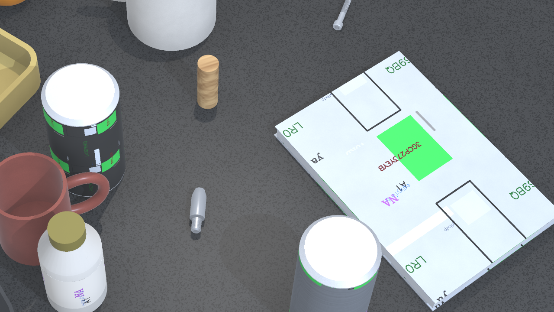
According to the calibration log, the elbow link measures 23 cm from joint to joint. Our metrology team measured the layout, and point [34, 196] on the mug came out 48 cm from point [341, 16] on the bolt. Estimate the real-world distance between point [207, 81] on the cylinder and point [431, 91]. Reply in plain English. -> 28.9 cm
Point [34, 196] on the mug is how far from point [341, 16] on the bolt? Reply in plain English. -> 48 cm, as you mentioned.
